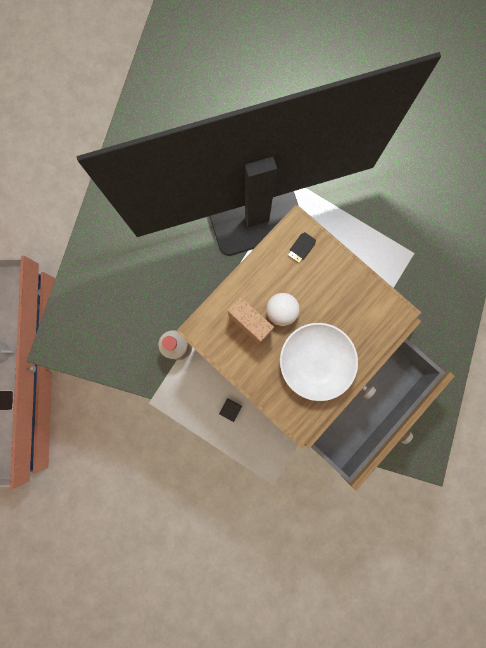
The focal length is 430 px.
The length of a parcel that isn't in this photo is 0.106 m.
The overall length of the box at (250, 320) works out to 0.071 m.
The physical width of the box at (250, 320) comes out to 0.034 m.
